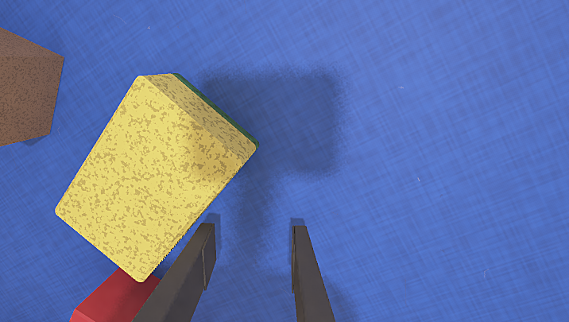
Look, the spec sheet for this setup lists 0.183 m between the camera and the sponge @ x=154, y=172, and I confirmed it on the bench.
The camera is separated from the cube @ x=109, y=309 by 0.218 m.
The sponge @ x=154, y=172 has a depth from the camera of 0.183 m.
